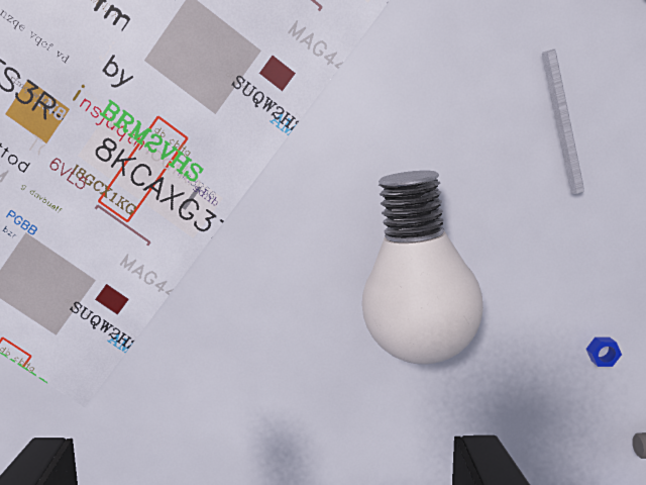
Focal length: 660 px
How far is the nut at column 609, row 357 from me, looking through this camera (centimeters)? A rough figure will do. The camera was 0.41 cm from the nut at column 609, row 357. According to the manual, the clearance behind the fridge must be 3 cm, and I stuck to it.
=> About 33 cm, going by the photo. Is 0.41 cm a typo?
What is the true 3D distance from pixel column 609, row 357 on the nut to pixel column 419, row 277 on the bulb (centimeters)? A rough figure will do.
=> 13 cm.
